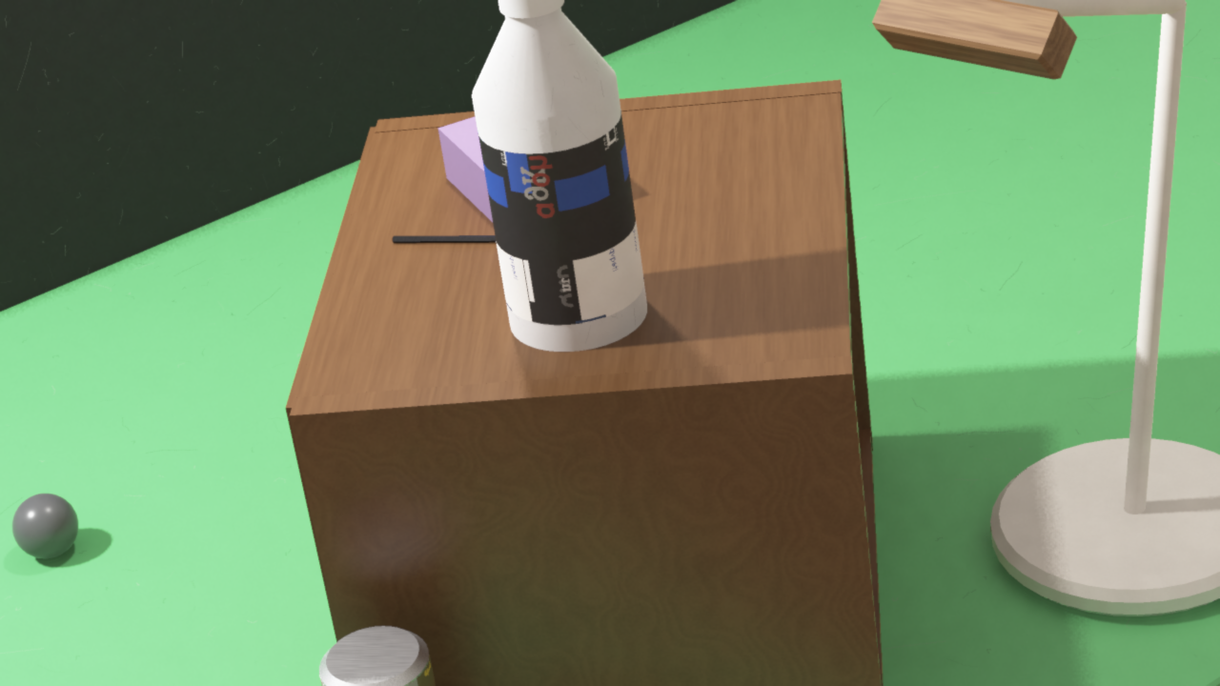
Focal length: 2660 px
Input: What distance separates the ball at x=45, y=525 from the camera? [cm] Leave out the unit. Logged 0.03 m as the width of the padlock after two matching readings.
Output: 160
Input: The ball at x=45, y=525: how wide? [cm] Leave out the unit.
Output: 4
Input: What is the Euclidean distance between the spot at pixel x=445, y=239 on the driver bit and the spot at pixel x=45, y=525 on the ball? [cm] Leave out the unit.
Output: 36
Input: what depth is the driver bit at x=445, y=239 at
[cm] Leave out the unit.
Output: 139
